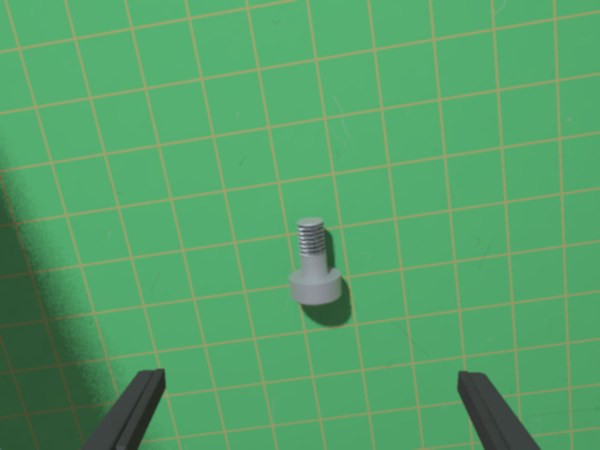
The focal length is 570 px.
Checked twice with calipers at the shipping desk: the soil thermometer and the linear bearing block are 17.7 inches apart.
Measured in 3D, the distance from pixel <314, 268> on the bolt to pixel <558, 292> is 4.5 inches.
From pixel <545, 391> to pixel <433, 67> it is 6.5 inches.
